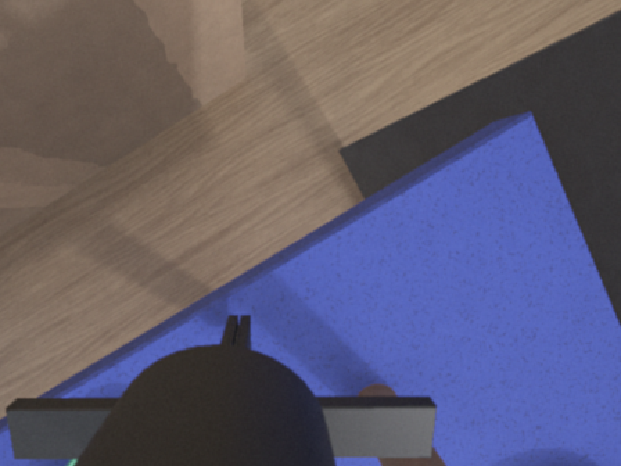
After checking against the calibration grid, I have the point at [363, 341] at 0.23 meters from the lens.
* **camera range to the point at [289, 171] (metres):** 1.281
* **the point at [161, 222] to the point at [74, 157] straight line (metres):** 0.371
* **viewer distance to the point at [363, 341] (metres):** 0.23
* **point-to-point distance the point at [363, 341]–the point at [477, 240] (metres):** 0.096
